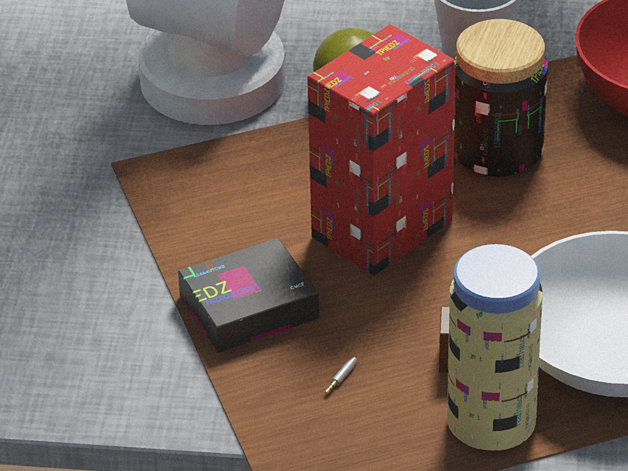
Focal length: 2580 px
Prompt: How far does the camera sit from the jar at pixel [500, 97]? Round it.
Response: 2.1 meters.

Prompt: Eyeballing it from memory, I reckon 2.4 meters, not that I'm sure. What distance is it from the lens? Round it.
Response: 2.1 meters.

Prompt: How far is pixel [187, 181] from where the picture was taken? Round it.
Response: 2.1 meters.

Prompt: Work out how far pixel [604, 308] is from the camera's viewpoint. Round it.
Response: 2 meters.

